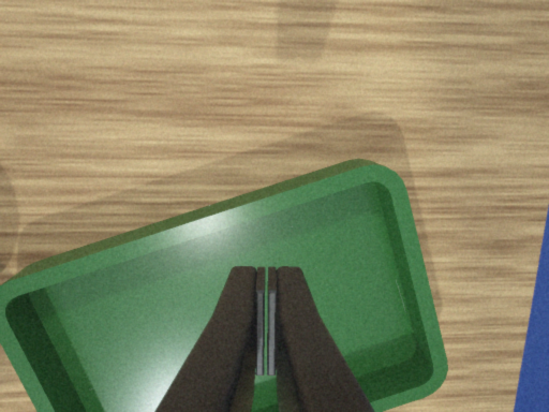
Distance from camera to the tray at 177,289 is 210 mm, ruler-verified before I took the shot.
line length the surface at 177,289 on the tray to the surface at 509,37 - 202 mm.
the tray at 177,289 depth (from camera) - 210 mm.
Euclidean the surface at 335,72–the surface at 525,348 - 1276 mm.
